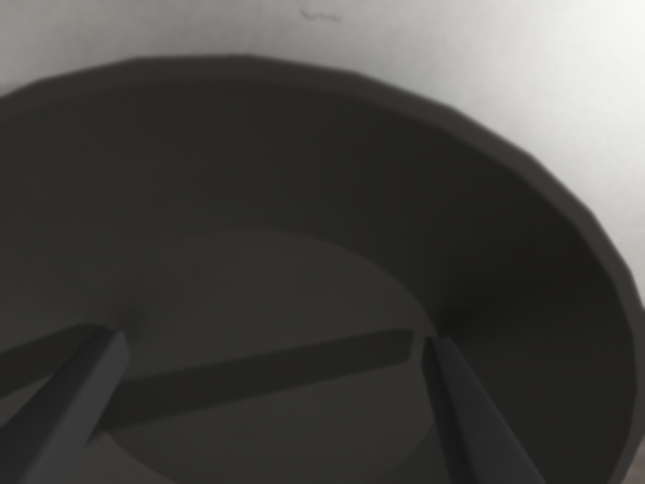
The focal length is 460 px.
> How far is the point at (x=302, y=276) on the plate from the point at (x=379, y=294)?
The point at (x=302, y=276) on the plate and the point at (x=379, y=294) are 0.7 inches apart.
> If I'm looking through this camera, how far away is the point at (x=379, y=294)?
Along the camera's viewing axis, the point at (x=379, y=294) is 3.9 inches out.
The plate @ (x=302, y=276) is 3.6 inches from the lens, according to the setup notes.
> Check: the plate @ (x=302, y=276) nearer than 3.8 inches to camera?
Yes
